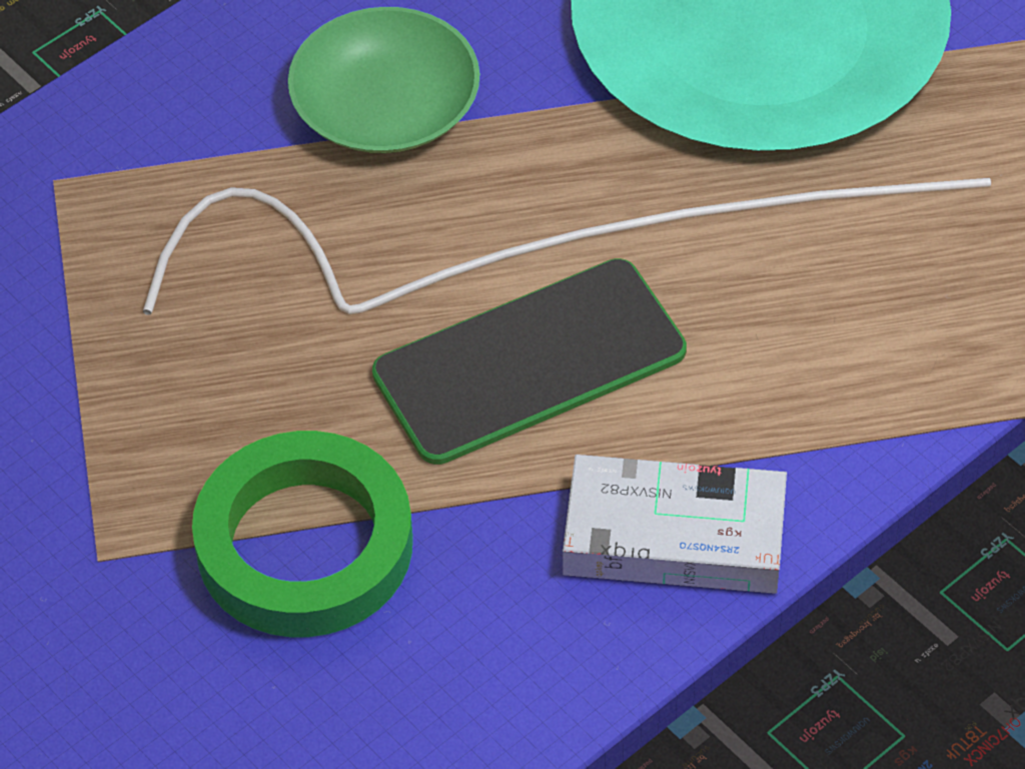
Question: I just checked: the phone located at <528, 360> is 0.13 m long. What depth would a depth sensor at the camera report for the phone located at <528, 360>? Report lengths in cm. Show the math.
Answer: True size = 13.0 cm (as stated)
Edges: (397, 416), (660, 303)
Size in pixels = sqrt((660 - 397)^2 + (416 - 303)^2) = 286 px
Focal length: about 3160 px
Distance from the camera = focal length * true size / size in pixels = 3160 * 13.0 / 286 = 143.6 cm
